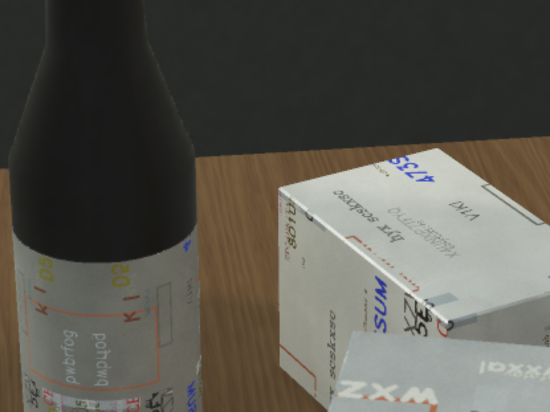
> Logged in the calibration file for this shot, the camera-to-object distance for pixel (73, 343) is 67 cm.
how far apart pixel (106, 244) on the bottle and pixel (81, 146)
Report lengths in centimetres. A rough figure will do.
Approximately 3 cm.
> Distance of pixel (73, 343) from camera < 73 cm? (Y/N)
Y.
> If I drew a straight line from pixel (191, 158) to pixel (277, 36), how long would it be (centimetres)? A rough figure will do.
Approximately 207 cm.
